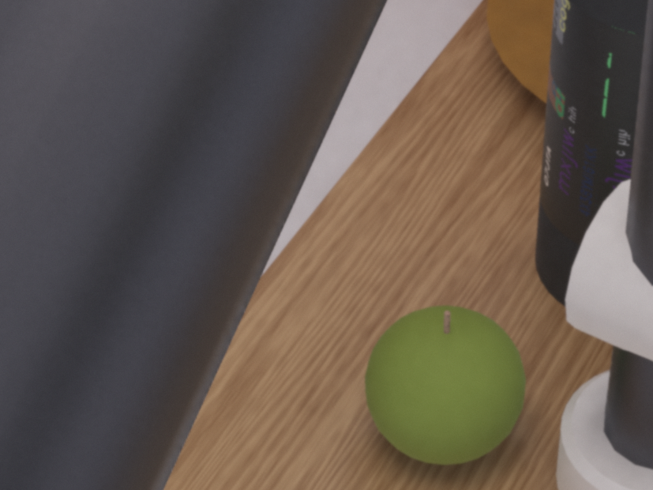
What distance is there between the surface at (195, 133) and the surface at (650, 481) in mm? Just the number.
496
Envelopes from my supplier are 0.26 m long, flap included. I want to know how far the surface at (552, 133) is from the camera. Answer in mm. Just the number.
725
